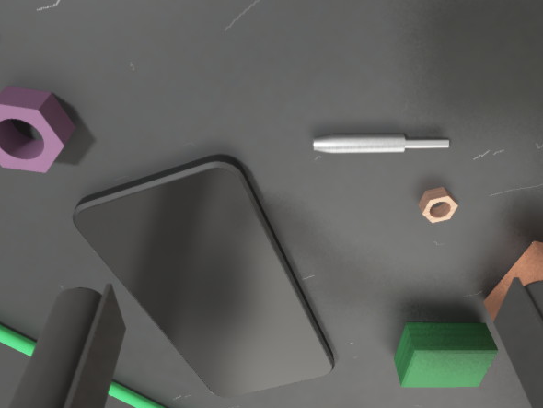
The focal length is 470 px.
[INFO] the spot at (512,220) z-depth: 21.2 centimeters
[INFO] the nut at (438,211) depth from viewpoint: 20.4 centimeters
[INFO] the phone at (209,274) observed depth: 21.7 centimeters
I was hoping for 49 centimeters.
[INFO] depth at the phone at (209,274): 21.7 centimeters
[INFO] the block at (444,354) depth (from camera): 24.1 centimeters
